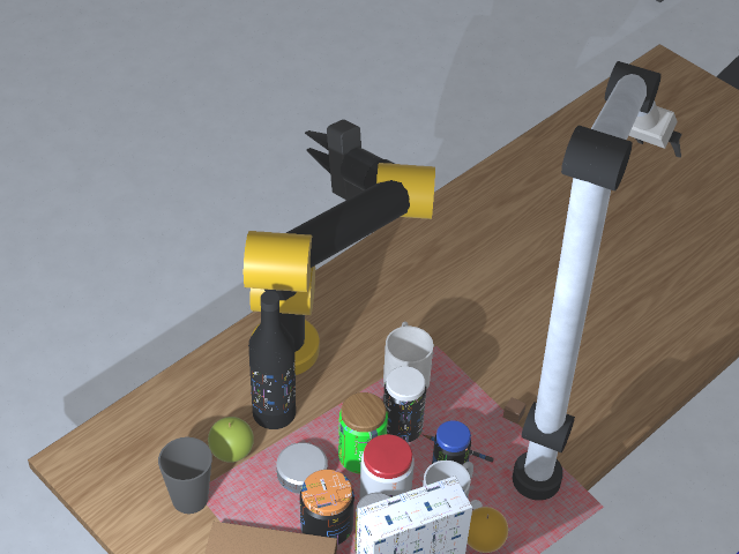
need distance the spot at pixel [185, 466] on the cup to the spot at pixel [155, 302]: about 123cm
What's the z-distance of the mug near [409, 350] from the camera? about 235cm
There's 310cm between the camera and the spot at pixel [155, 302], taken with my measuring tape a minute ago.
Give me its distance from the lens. 310cm
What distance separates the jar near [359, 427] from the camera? about 197cm
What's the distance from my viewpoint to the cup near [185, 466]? about 200cm
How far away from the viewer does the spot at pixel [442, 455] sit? about 200cm
